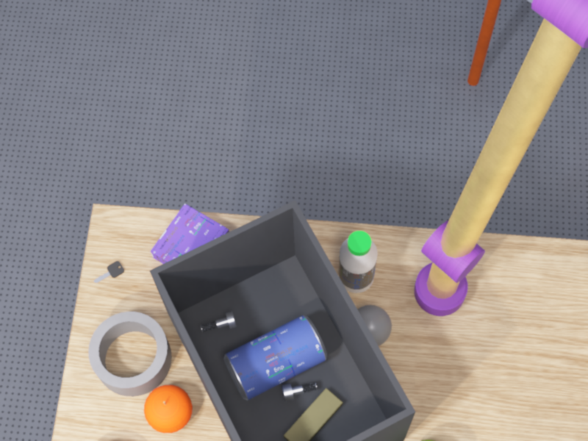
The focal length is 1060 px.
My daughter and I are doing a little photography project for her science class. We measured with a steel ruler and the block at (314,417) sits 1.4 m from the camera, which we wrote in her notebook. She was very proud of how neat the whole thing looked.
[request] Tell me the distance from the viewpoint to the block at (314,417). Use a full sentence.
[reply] Along the camera's viewing axis, the block at (314,417) is 1.4 m out.
